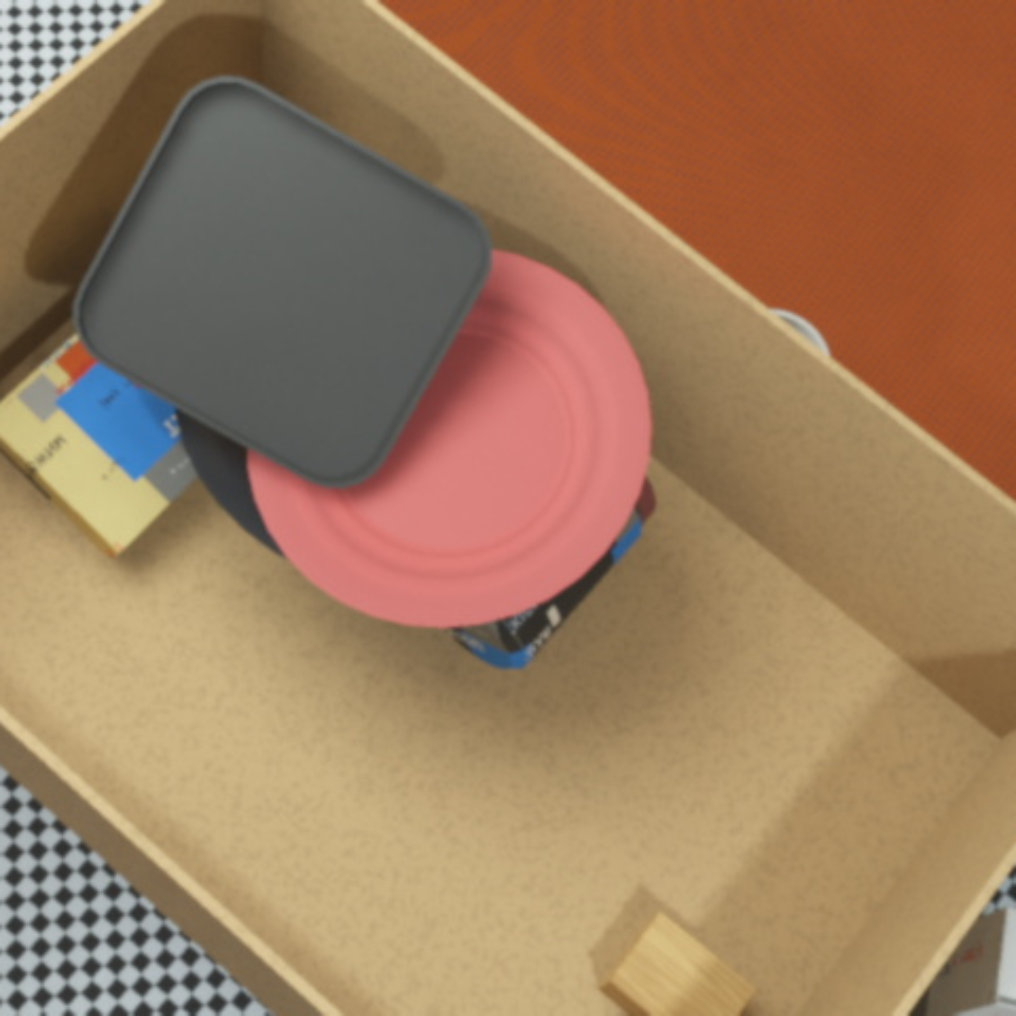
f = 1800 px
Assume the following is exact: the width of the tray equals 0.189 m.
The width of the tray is 0.189 m.
